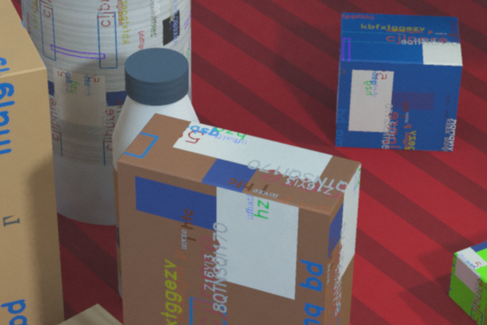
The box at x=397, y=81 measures 6.7 cm across.
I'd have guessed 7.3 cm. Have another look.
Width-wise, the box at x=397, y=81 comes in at 6.7 cm.
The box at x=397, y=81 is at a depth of 88.7 cm.
